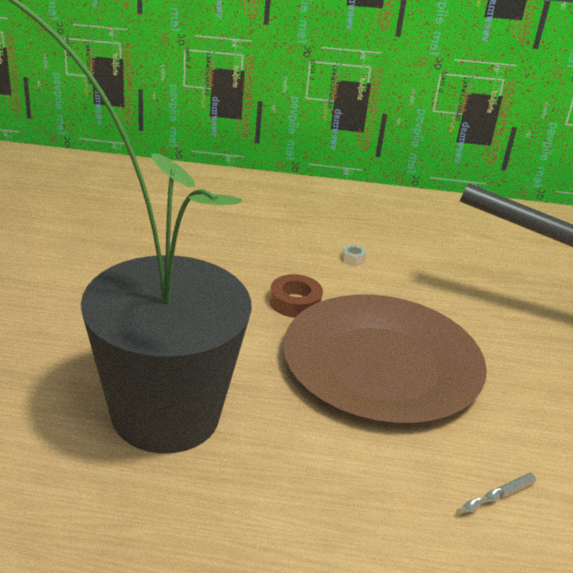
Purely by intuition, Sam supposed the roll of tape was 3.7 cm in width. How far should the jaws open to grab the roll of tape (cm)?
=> 5.8
